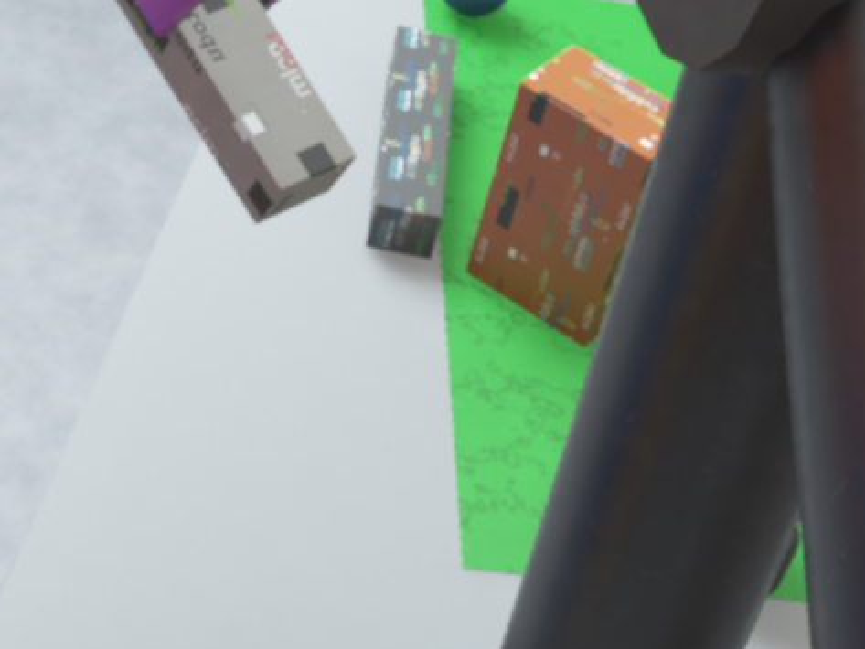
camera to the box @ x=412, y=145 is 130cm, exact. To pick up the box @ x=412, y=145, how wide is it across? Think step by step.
Distance ~ 130.0 cm, as given
Edge pixels: (379, 138), (446, 146)
Size in pixels = sqrt((446 - 379)**2 + (146 - 138)**2) = 67 px
Focal length ~ 1960 px
Actual size = distance * size in pixels / focal length = 130.0 * 67 / 1960 = 4.4 cm
